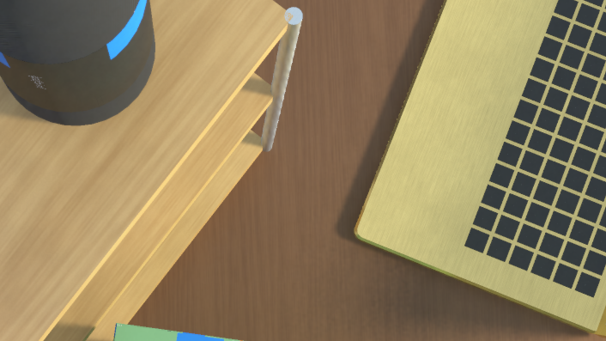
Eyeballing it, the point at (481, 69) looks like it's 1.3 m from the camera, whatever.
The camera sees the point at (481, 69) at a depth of 1.322 m.
